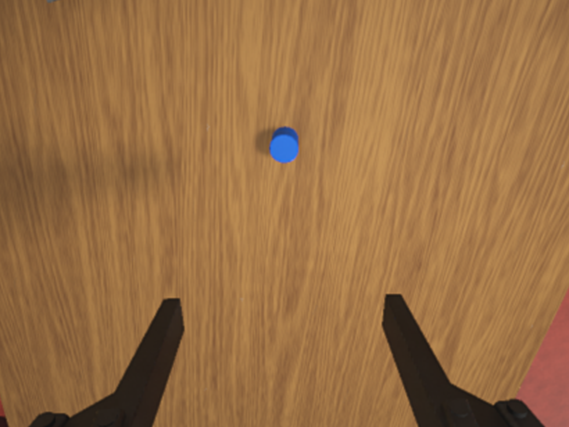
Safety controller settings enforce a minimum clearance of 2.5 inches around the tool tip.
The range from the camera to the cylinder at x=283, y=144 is 14.9 inches.
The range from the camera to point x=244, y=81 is 15.4 inches.
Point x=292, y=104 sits 15.7 inches from the camera.
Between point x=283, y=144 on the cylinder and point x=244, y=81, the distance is 3 inches.
